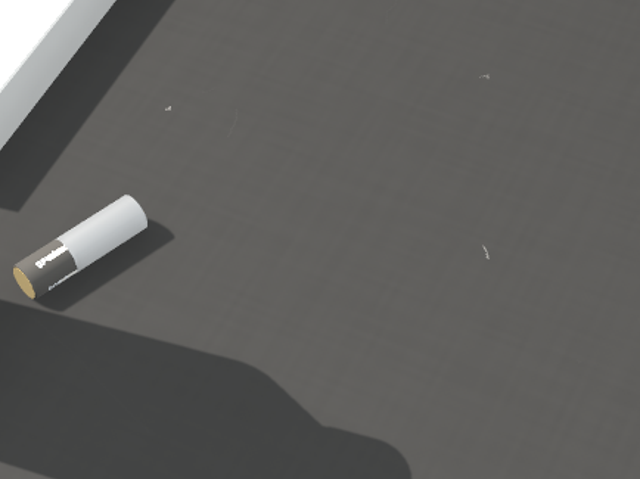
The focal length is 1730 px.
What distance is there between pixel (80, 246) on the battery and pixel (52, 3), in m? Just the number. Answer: 0.117
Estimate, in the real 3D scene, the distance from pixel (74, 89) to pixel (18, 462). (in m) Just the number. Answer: 0.174
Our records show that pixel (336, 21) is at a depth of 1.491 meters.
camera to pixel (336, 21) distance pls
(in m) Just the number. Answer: 1.491
